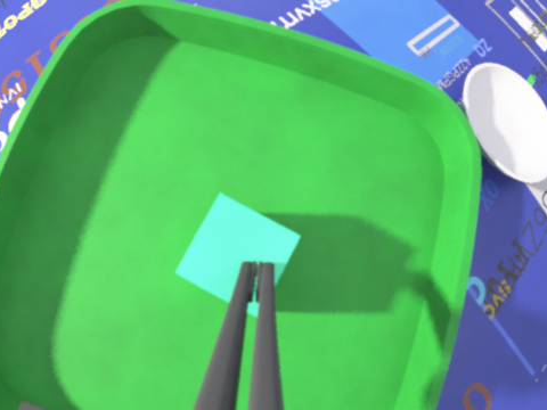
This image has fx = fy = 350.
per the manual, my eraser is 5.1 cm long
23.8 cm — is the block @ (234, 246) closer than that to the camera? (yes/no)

Yes.

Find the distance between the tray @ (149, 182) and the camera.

19.8 cm.

